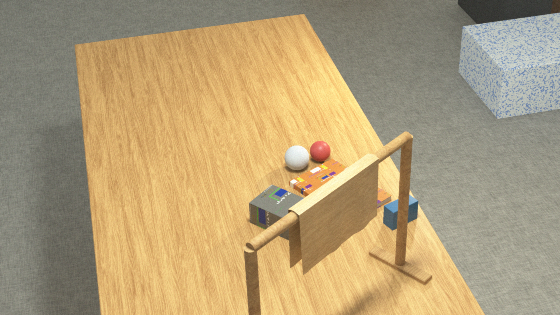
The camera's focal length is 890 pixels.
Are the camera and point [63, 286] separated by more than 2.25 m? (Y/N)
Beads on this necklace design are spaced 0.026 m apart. Y
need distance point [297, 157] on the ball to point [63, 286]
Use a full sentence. The straight-line distance between point [297, 157] on the ball and point [63, 286] is 1.2 m.
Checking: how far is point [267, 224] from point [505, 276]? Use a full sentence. Measured in 3D, the distance from point [267, 224] to point [505, 276] is 1.25 m.
